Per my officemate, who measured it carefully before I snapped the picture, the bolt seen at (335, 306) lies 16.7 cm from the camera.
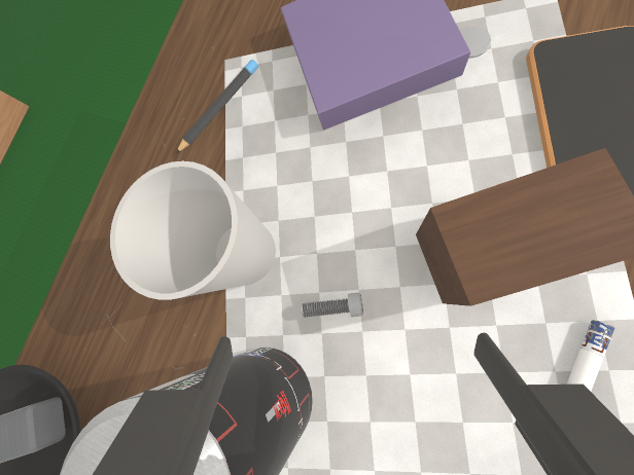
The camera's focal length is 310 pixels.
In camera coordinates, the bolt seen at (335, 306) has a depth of 16.7 cm.
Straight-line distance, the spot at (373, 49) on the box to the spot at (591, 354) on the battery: 19.1 cm.
